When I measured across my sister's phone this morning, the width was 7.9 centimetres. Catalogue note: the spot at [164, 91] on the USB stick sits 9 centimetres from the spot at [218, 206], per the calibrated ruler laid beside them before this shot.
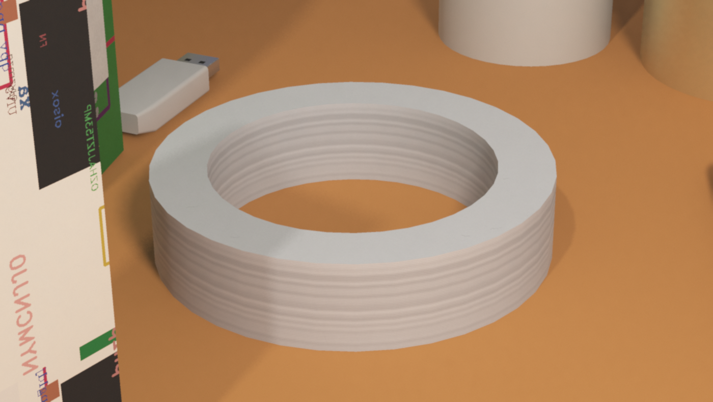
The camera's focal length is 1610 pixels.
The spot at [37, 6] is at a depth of 22.9 centimetres.
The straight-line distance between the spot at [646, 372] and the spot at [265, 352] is 7.4 centimetres.
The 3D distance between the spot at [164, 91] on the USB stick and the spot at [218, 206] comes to 9 centimetres.
